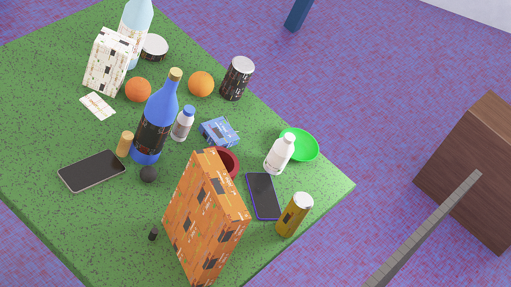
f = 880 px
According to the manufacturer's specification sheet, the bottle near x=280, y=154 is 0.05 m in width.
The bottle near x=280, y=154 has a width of 0.05 m.
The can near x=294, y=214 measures 0.05 m across.
